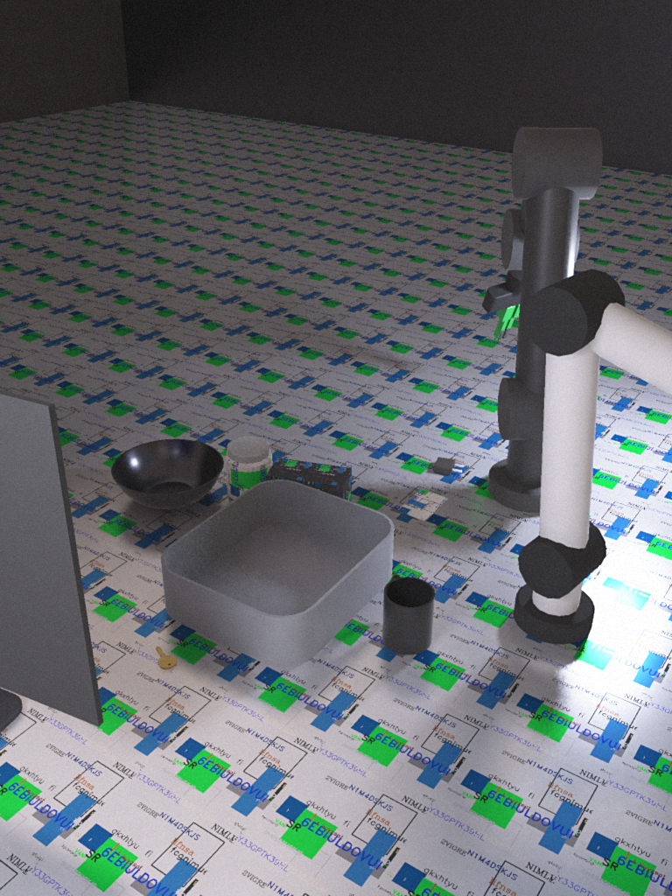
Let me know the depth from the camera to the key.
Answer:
1.26 metres
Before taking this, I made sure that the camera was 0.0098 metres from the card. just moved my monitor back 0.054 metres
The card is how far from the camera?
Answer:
About 1.61 metres, going by the photo. Is 0.0098 metres a typo?
